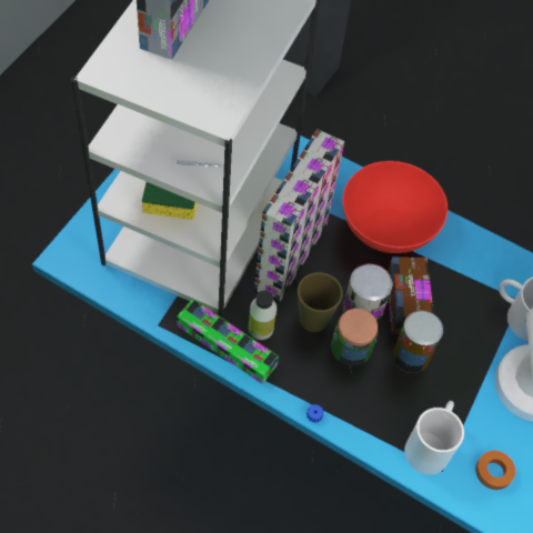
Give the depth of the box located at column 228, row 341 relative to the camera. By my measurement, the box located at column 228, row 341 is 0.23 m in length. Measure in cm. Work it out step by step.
Actual size ≈ 23.0 cm (from the question)
Edge pixels: (182, 310), (271, 371)
Apparent size = √((271 - 182)² + (371 - 310)²) = 108 px
Focal length ≈ 970 px
Distance = focal length · actual size / apparent size = 970 · 23.0 / 108 = 206.6 cm
